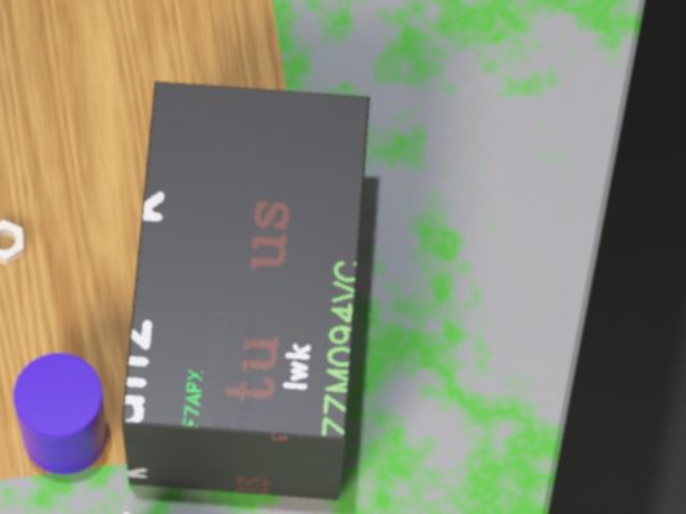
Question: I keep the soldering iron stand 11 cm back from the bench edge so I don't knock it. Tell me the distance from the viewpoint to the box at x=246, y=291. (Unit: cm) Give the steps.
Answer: Actual size ≈ 13.7 cm
Edges: (228, 490), (259, 88)
Size in pixels = √((259 − 228)² + (490 − 88)²) = 403 px
Focal length ≈ 2870 px
Distance from the camera = focal length × actual size / size in pixels = 2870 × 13.7 / 403 = 97.6 cm
